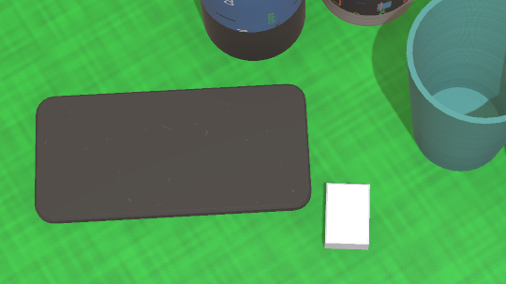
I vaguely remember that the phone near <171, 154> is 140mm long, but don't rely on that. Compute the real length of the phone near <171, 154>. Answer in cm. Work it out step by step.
Distance ≈ 74.6 cm
Endpoints: (36, 160), (308, 146)
Apparent span = sqrt((308 - 36)^2 + (160 - 146)^2) = 272 px
Focal length ≈ 1340 px
True span = distance * apparent span / focal length = 74.6 * 272 / 1340 = 15.1 cm
